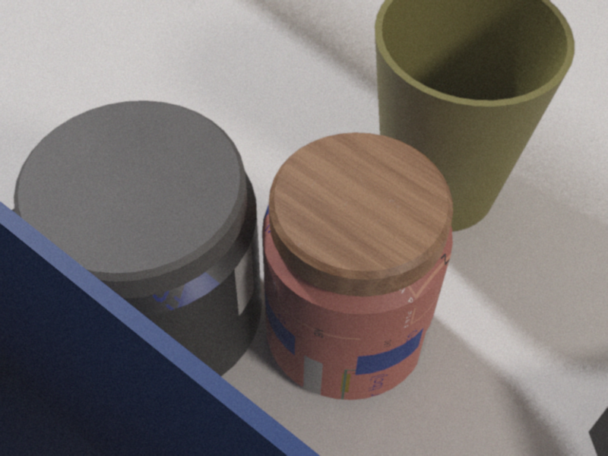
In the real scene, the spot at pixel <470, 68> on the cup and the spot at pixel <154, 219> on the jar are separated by 7in, point to point.
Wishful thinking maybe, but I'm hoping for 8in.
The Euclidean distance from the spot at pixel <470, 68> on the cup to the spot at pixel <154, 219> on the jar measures 7in.
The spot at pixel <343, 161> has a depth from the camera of 12in.
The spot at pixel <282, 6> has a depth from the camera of 20in.
